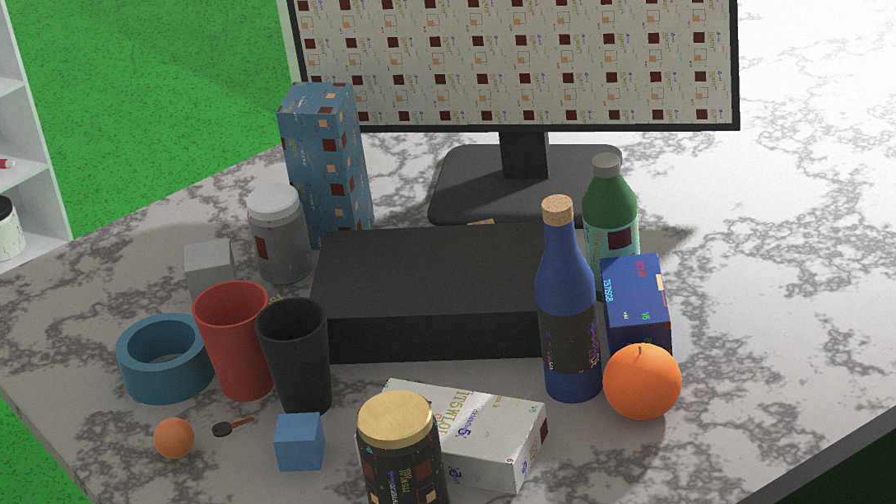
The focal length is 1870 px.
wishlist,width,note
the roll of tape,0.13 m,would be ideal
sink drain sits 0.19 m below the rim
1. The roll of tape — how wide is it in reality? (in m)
0.09
